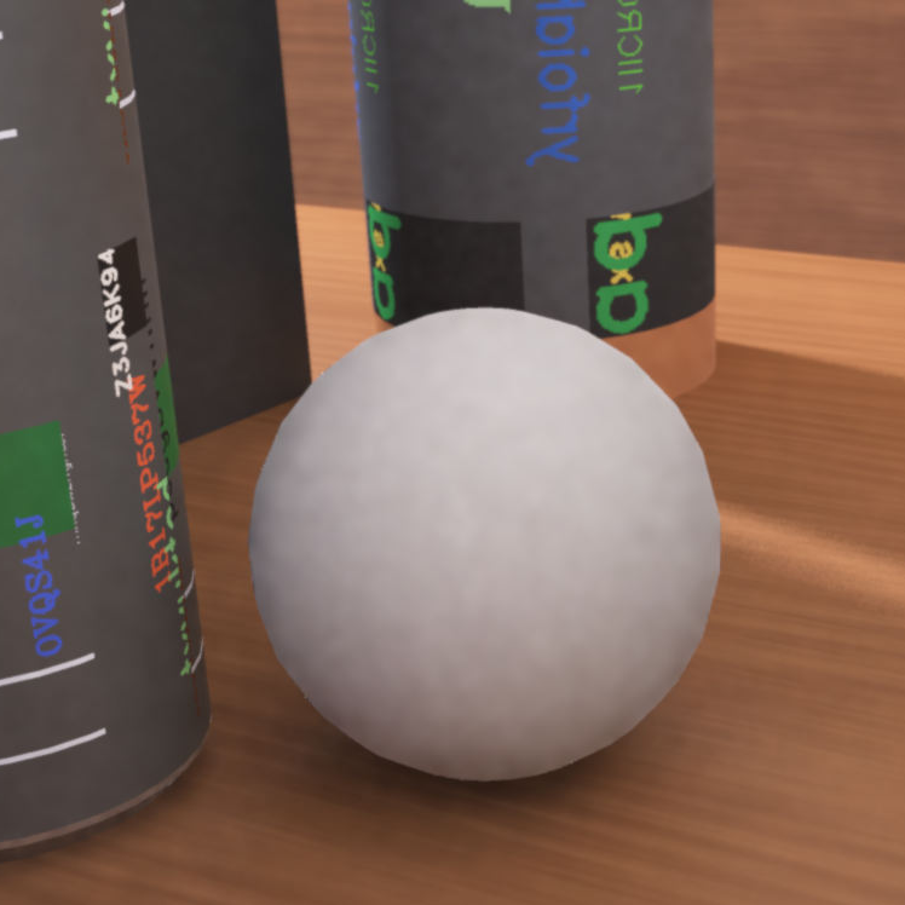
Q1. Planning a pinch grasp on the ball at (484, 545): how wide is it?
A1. Around 5.4cm

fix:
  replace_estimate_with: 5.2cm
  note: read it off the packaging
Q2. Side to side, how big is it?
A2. 5.2cm

